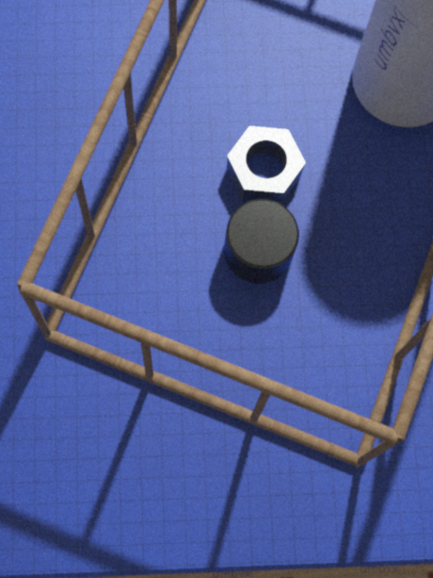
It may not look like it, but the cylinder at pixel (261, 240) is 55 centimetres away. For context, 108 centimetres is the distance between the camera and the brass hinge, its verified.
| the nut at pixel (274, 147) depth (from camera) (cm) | 59 |
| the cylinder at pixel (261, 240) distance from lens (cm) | 55 |
